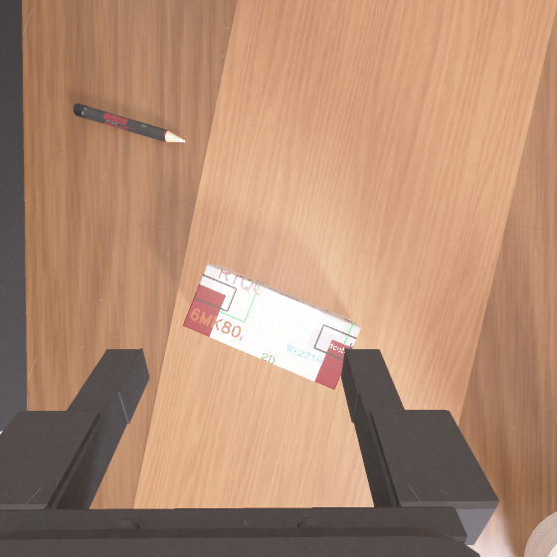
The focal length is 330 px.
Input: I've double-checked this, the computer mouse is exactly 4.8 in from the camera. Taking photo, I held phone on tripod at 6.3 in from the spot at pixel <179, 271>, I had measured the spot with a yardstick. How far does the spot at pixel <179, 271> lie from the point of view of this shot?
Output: 6.3 in
